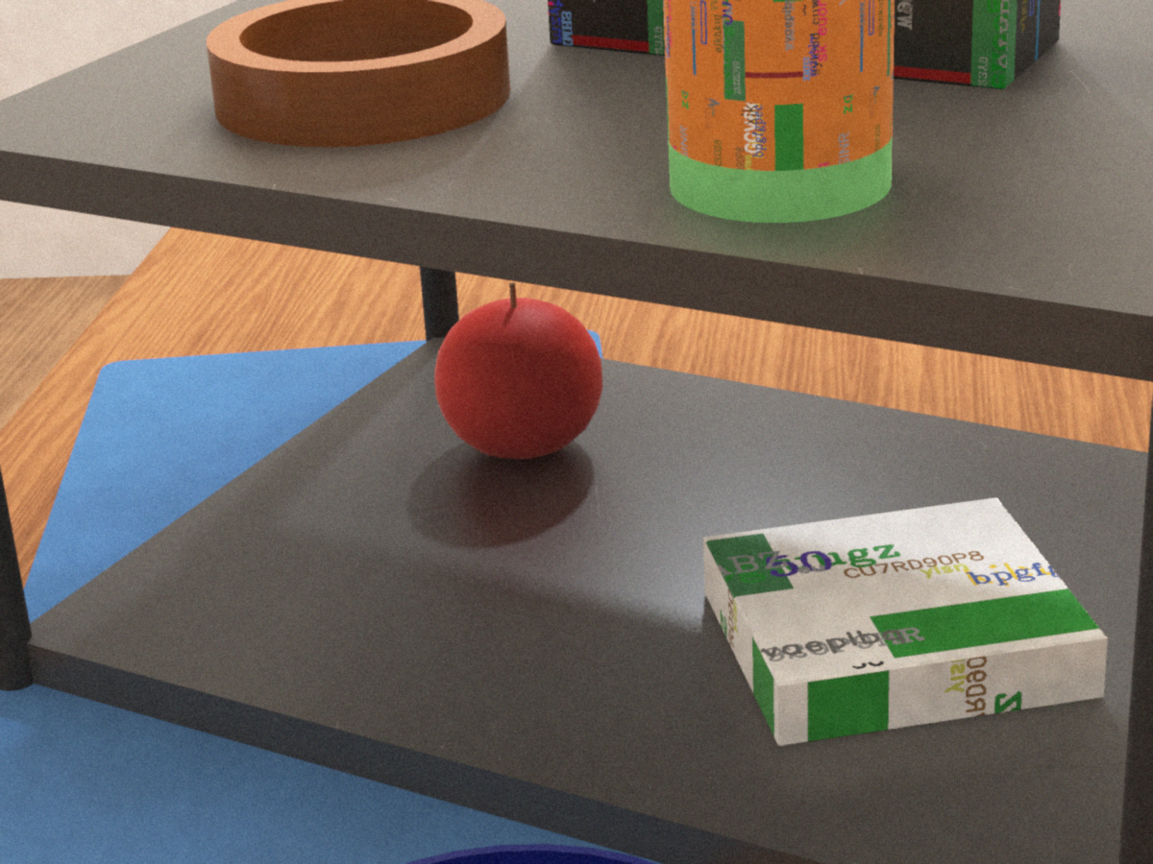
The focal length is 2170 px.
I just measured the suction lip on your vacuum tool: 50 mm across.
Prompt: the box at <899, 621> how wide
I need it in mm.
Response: I'd put it at 116 mm.

